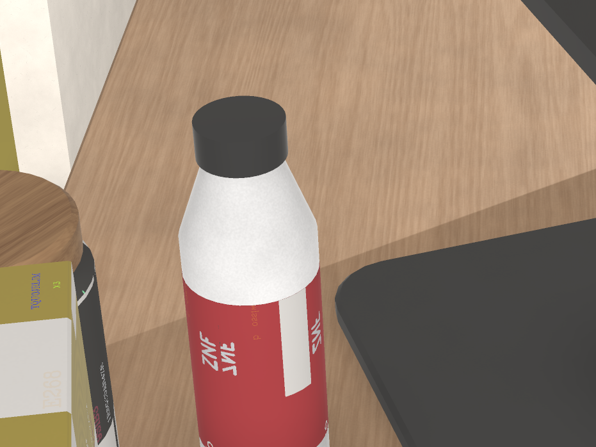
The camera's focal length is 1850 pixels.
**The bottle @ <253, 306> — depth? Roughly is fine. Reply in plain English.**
It's roughly 60 centimetres from the lens.

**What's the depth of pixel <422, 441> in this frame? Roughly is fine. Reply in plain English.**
It's 65 centimetres away.

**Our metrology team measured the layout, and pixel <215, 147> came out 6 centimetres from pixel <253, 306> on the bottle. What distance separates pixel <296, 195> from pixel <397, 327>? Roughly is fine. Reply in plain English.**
Straight line: 14 centimetres.

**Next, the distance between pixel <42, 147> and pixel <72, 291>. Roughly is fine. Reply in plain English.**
Straight line: 224 centimetres.

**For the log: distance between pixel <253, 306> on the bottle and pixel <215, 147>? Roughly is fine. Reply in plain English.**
Using the given value, 6 centimetres.

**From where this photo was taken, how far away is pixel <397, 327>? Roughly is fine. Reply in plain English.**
The depth is 76 centimetres.

